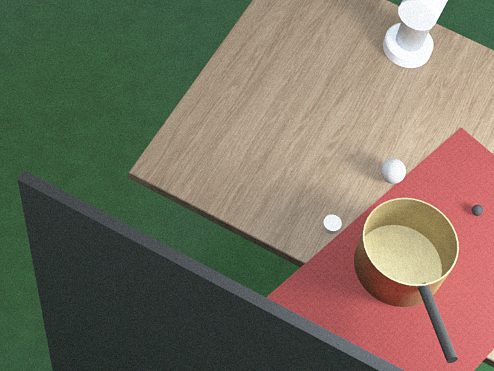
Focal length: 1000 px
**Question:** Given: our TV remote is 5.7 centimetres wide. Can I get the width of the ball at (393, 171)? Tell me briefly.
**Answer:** About 5 centimetres across.

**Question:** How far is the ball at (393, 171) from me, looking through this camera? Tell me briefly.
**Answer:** 221 centimetres, roughly.

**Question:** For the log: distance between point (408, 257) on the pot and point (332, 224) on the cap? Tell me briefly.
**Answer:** I get 18 centimetres.

